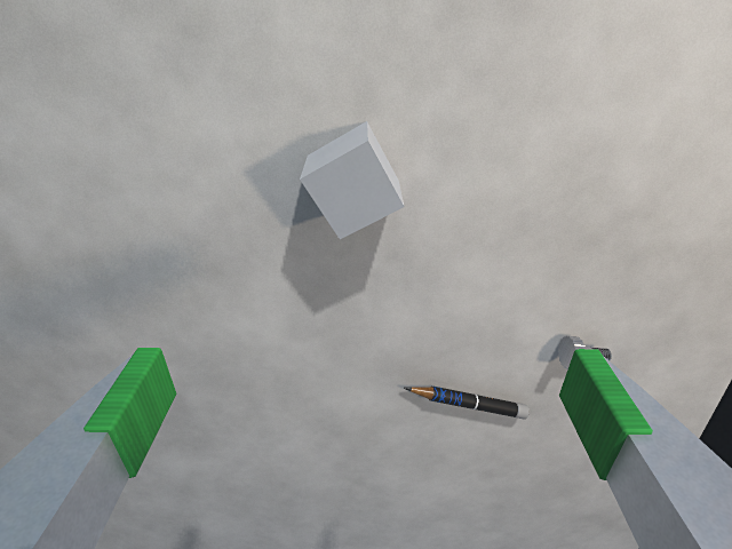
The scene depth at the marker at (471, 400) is 33.7 centimeters.
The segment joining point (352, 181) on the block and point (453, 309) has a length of 13.4 centimeters.
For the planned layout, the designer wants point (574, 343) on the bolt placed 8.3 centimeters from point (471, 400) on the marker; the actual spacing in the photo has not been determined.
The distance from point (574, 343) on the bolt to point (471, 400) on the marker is 9 centimeters.
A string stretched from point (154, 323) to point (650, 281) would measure 34.5 centimeters.
